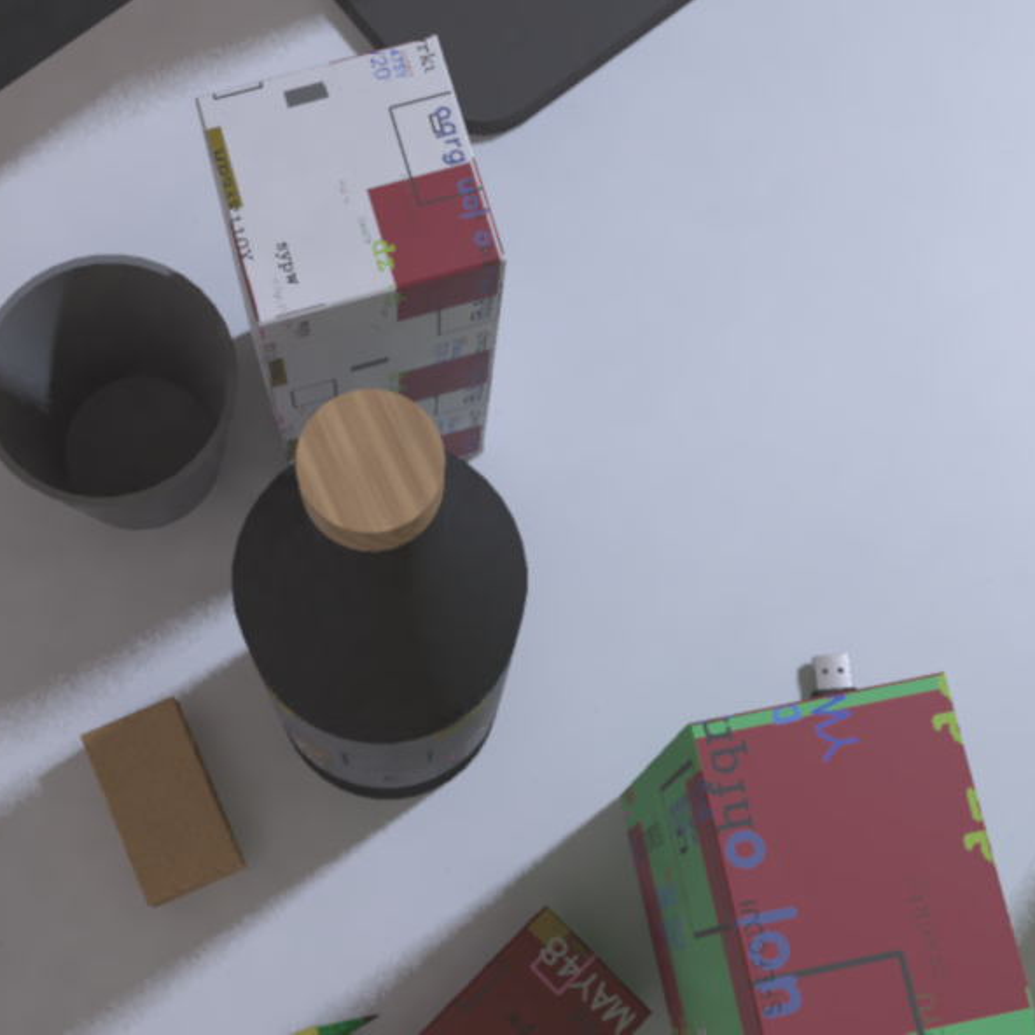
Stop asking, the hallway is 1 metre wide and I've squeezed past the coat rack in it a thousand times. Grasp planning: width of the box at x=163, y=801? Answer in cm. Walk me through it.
Depth ~ 67.3 cm
Opposite edges: (115, 821), (212, 782)
Apparent size = sqrt((212 - 115)**2 + (821 - 782)**2) = 105 px
Focal length ~ 2050 px
Actual size = depth * apparent size / focal length = 67.3 * 105 / 2050 = 3.4 cm
